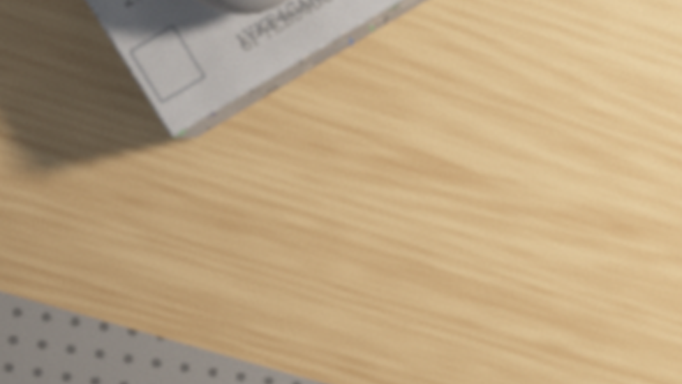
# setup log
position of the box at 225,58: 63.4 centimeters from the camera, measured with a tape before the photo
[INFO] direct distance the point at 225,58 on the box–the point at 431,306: 19.4 centimeters
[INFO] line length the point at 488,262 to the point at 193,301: 17.5 centimeters
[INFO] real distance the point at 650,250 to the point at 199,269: 26.7 centimeters
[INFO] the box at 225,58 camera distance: 63.4 centimeters
